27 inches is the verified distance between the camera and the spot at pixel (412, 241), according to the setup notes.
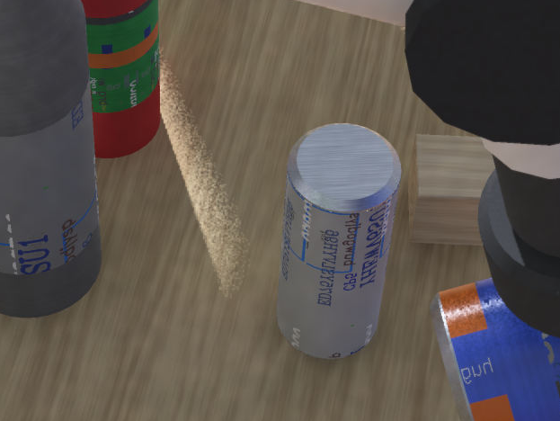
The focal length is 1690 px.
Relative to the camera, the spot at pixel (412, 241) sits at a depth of 27 inches.
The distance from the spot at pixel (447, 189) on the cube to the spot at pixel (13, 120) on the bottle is 7.3 inches.
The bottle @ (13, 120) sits 22.1 inches from the camera.
